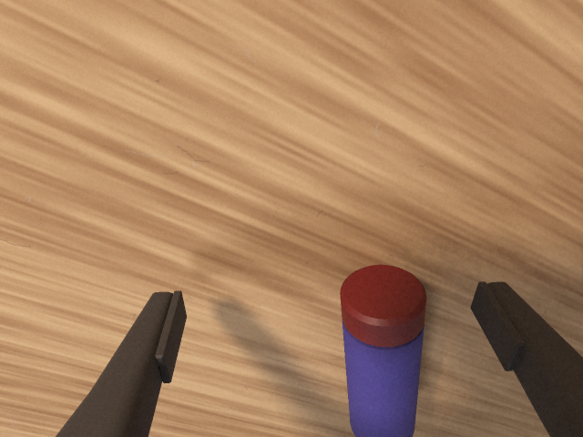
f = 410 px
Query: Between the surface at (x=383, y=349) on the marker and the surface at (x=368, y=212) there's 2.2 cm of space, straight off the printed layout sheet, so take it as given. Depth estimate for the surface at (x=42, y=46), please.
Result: ~5 cm
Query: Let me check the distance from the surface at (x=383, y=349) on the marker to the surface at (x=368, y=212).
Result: 2.2 cm
